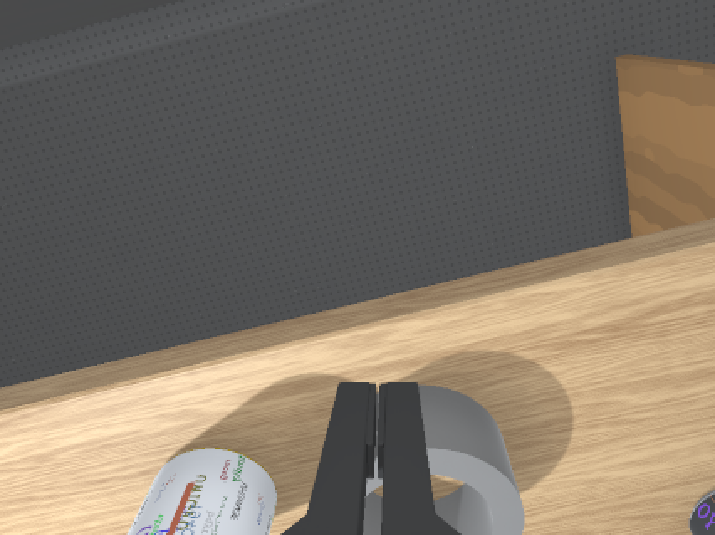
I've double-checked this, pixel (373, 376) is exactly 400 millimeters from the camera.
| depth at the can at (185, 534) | 362 millimeters |
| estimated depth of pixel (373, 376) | 400 millimeters |
